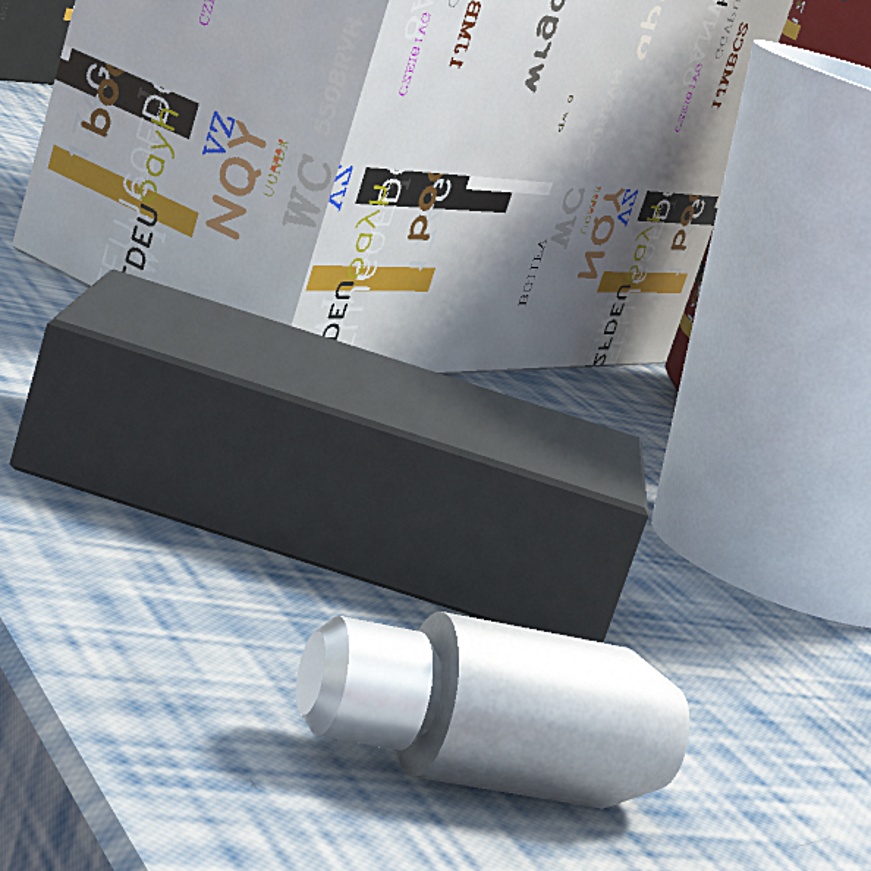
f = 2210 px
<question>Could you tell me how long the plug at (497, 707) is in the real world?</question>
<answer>4.6 centimetres</answer>
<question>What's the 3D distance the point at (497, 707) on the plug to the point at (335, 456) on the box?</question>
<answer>7 centimetres</answer>
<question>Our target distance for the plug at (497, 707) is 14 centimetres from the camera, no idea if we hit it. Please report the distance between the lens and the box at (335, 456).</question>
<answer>30.5 centimetres</answer>
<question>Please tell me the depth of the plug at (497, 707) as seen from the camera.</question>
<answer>24.5 centimetres</answer>
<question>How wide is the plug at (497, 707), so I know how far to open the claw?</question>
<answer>1.8 centimetres</answer>
